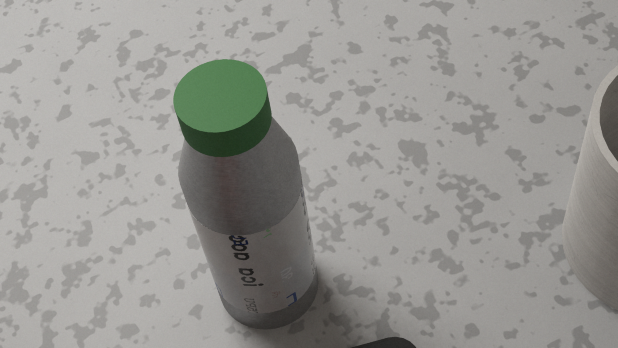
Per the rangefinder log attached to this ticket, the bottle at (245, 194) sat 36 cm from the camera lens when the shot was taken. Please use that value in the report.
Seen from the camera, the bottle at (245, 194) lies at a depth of 36 cm.
